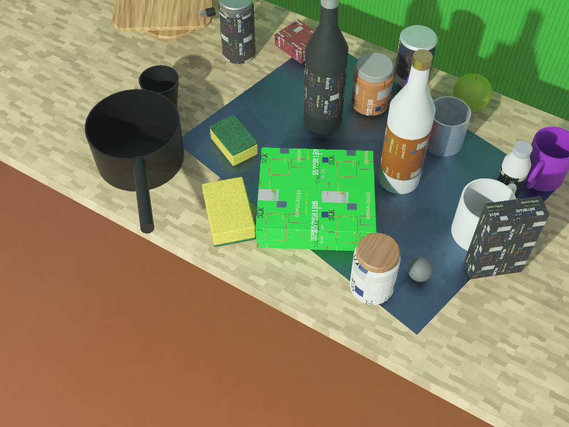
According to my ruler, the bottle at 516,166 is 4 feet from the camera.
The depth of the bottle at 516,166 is 4 feet.
